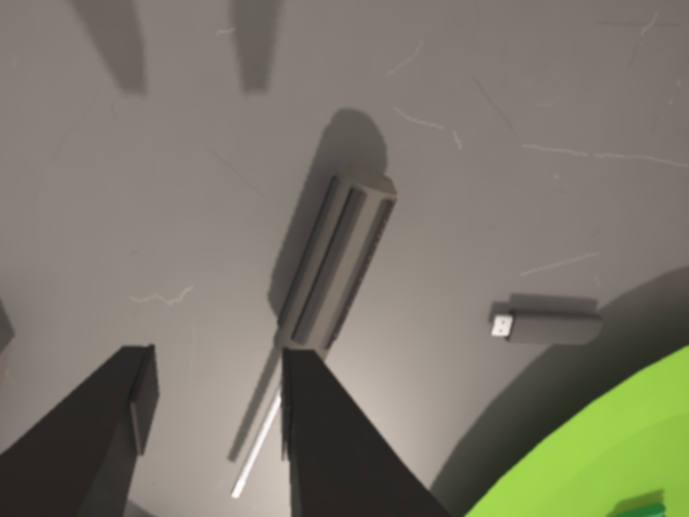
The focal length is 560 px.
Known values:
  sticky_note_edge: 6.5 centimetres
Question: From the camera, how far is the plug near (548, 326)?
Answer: Looks like 20.6 centimetres.

